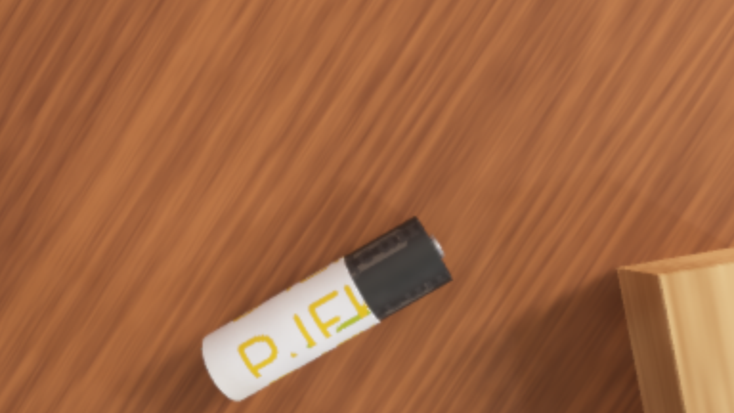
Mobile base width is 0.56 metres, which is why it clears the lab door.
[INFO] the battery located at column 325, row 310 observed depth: 0.15 metres.
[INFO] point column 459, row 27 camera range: 0.17 metres.
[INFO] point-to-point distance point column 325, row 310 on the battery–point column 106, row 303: 0.08 metres.
